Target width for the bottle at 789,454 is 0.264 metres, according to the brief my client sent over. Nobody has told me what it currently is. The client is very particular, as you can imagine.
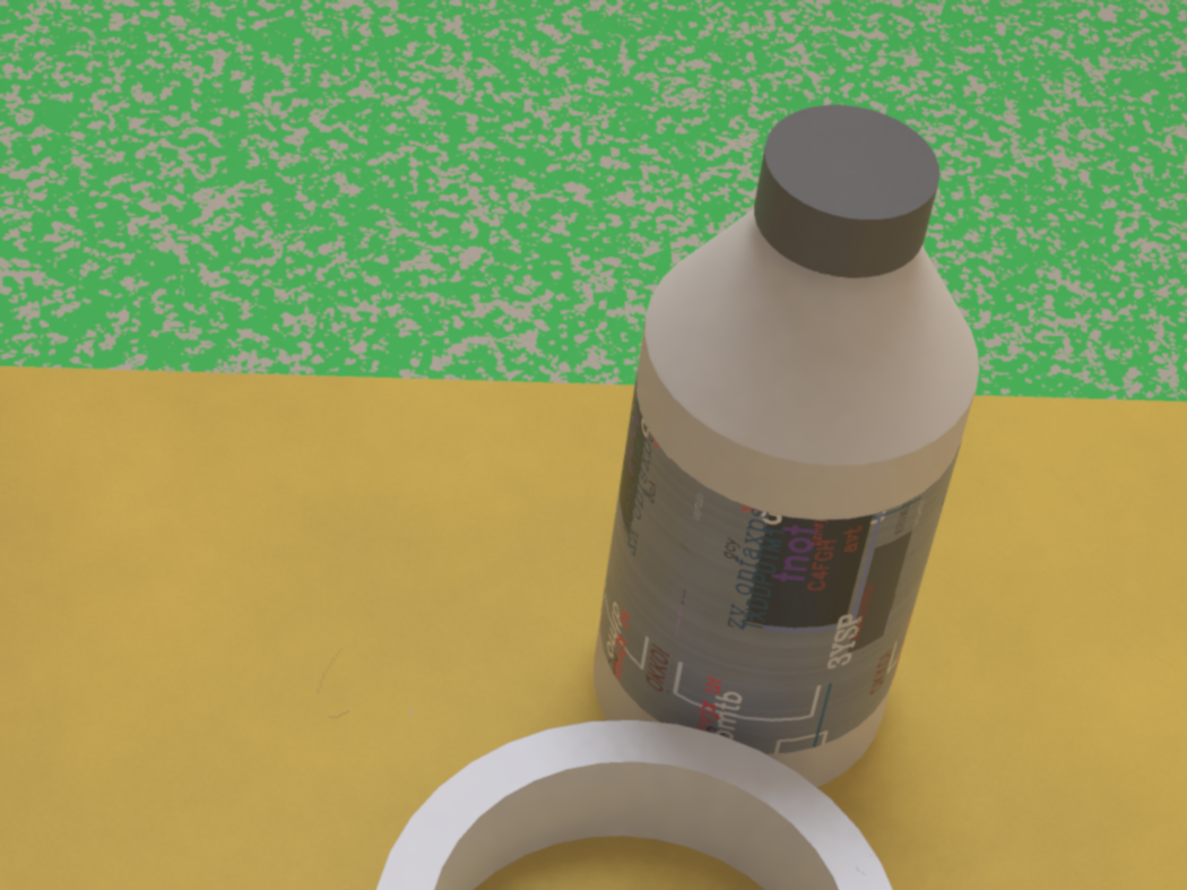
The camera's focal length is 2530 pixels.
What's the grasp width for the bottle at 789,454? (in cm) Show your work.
Depth ≈ 45.4 cm
Edge pixels: (634, 388), (949, 478)
Size in the image = sqrt((949 - 634)^2 + (478 - 388)^2) = 328 px
Physical size = depth * size in the image / focal length = 45.4 * 328 / 2530 = 5.9 cm
